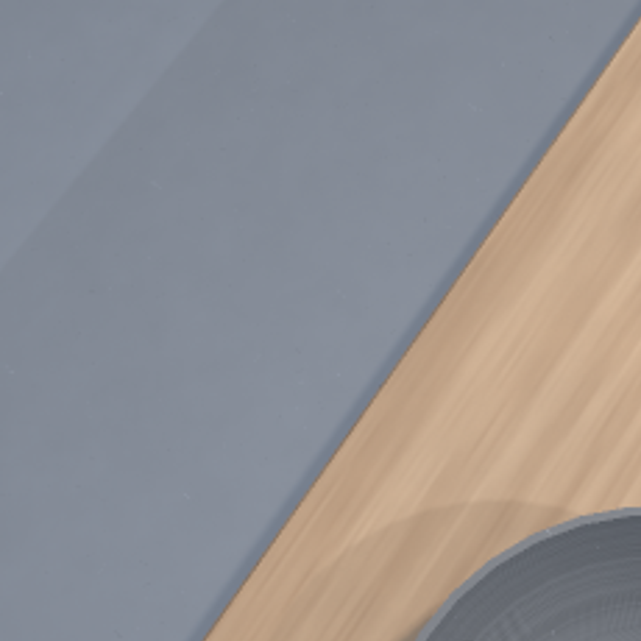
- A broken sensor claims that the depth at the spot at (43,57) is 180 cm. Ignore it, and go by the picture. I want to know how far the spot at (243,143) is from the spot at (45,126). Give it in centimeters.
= 30
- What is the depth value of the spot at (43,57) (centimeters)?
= 172
